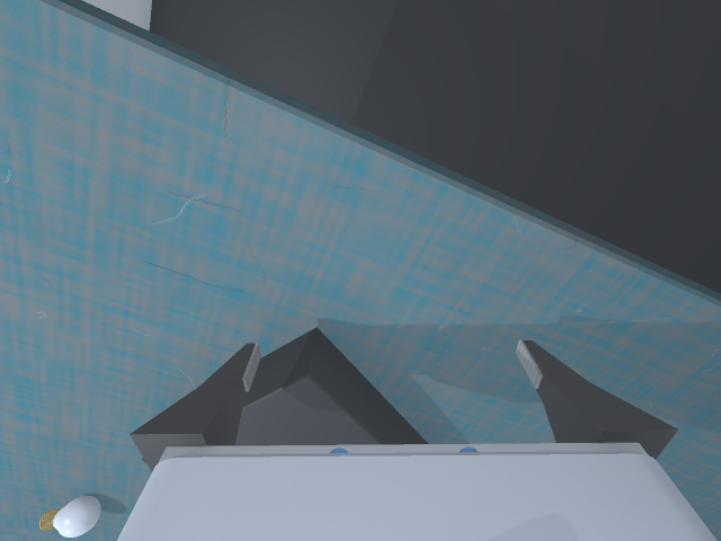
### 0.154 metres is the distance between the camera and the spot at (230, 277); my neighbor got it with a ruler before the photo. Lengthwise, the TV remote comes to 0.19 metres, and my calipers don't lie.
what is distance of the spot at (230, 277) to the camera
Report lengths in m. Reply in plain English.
0.154 metres from the camera.

